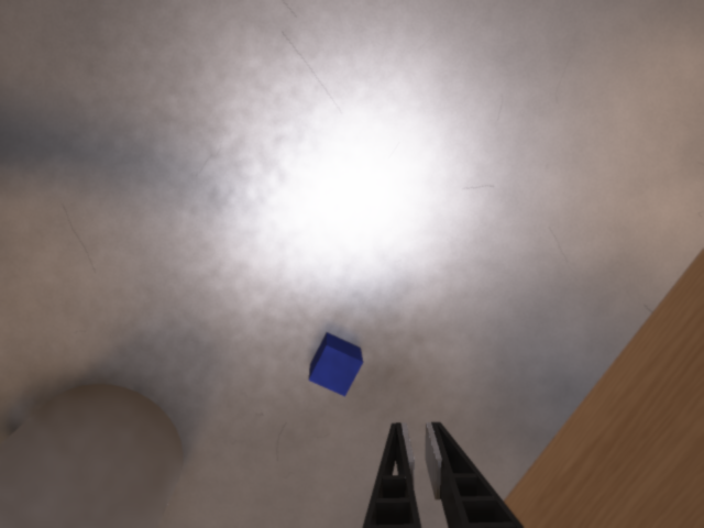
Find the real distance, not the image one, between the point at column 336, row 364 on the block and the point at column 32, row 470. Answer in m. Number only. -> 0.113
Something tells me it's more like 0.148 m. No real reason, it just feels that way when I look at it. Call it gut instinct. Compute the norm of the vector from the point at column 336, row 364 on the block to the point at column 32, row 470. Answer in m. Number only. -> 0.113
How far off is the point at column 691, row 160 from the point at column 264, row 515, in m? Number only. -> 0.255
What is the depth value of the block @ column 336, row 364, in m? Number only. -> 0.223
